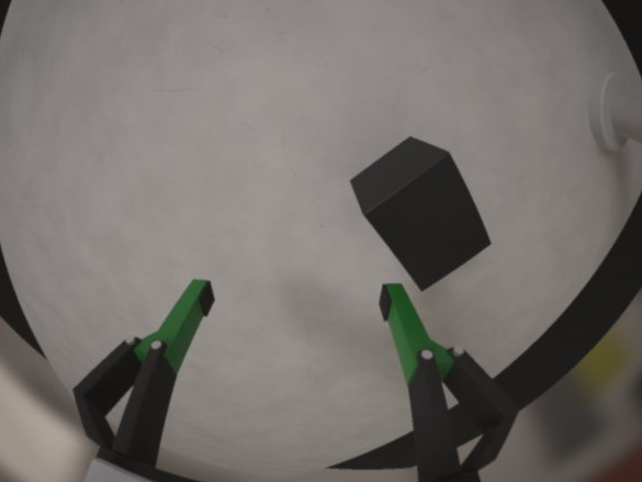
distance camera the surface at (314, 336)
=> In camera coordinates, the surface at (314, 336) has a depth of 273 mm.
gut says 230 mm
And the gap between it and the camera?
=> In camera coordinates, the surface at (314, 336) has a depth of 273 mm.
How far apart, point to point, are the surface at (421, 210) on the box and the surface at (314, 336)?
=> Straight-line distance, the surface at (421, 210) on the box to the surface at (314, 336): 195 mm.
